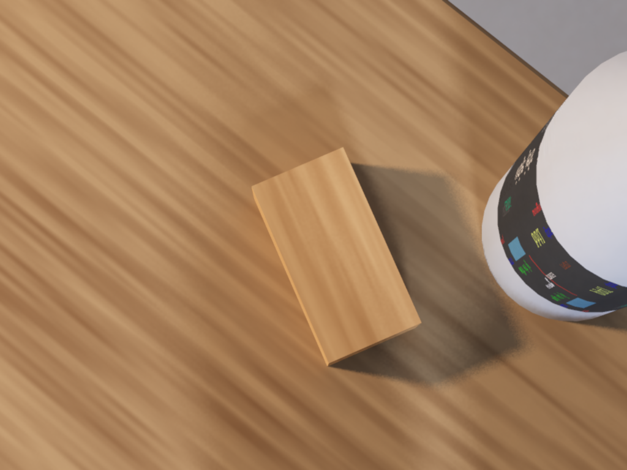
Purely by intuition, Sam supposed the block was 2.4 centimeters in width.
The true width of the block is 3.3 centimeters.
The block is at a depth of 45.9 centimeters.
